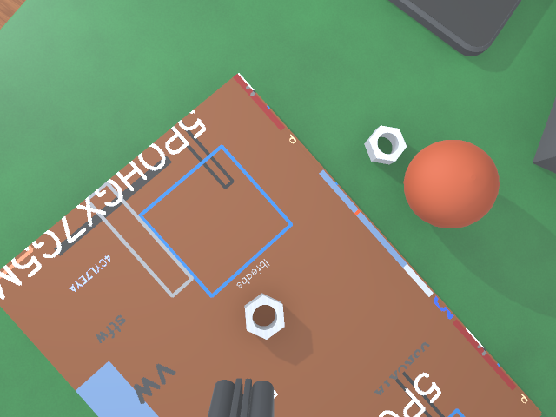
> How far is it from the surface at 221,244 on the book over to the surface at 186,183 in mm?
31 mm
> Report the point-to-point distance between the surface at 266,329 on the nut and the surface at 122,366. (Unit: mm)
63 mm
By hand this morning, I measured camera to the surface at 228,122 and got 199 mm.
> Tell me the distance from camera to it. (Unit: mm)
199 mm
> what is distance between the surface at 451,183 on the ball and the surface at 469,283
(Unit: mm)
64 mm
